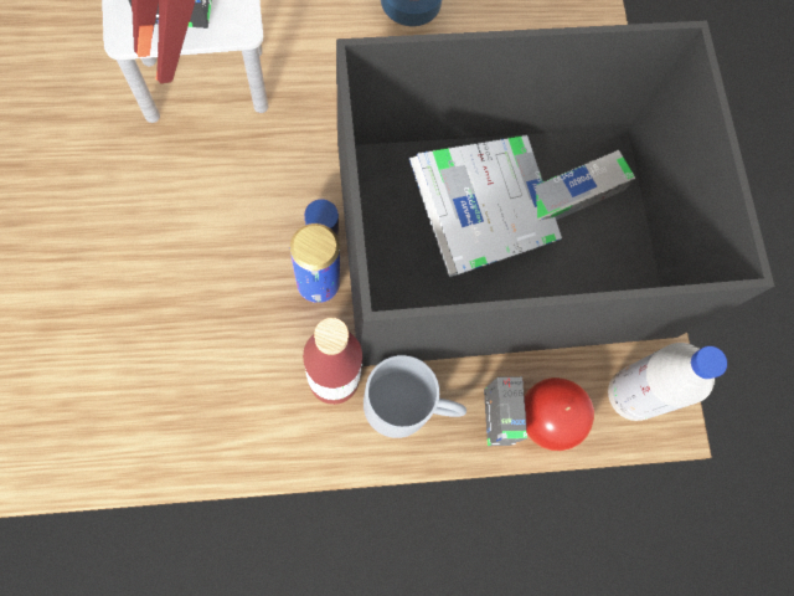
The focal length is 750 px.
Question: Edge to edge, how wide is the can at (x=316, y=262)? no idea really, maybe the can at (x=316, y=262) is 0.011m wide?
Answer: about 0.049m

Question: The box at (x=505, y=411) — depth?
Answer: about 0.808m

